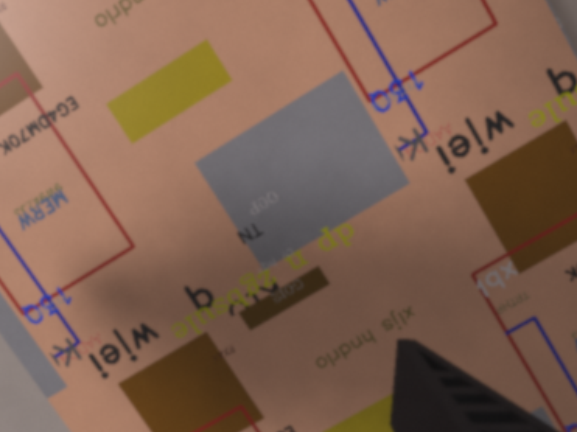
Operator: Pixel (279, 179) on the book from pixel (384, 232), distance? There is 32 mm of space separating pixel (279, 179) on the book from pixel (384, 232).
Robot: 32 mm
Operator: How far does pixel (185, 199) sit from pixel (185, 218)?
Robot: 5 mm
